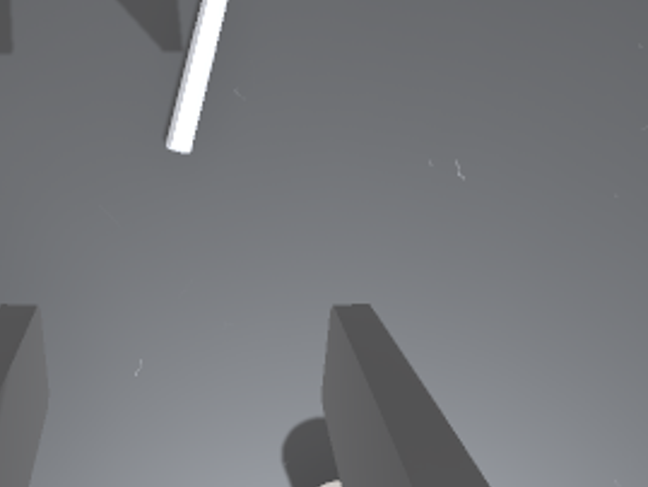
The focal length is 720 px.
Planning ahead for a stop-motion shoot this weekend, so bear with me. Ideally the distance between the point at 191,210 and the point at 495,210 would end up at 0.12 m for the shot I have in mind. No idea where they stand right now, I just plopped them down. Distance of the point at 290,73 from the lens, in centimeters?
Close to 19.8 cm.
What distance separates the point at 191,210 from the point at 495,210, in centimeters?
Around 8.8 cm, point to point.
